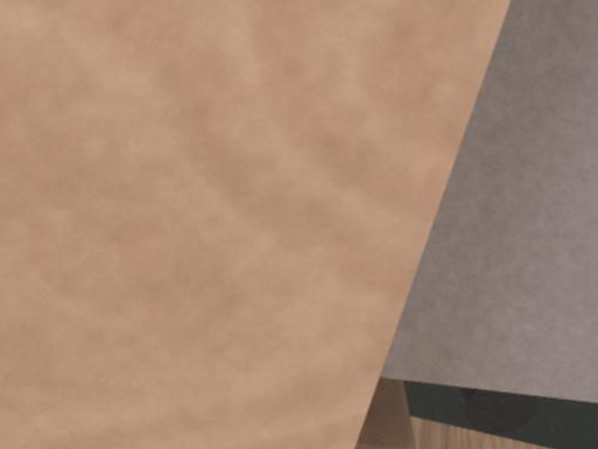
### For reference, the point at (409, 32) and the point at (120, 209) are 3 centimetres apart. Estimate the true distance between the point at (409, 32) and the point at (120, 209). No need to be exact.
3 centimetres

